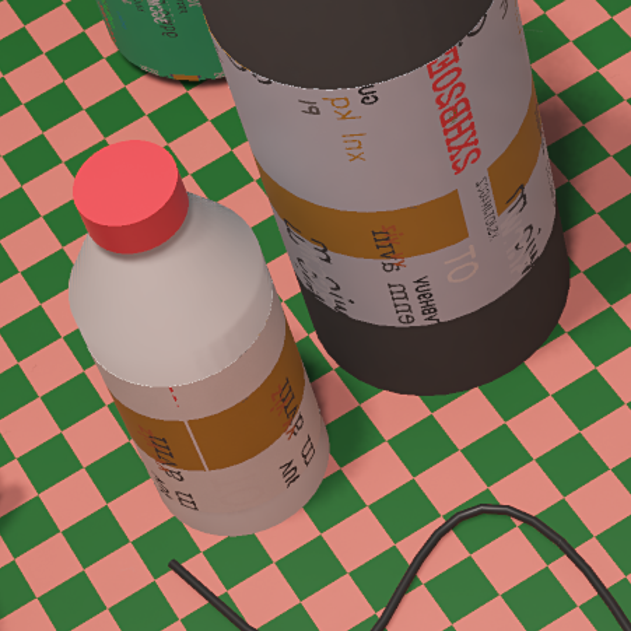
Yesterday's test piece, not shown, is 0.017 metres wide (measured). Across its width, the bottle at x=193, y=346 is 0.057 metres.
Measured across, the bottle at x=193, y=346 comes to 0.057 metres.
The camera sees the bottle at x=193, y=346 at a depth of 0.711 metres.
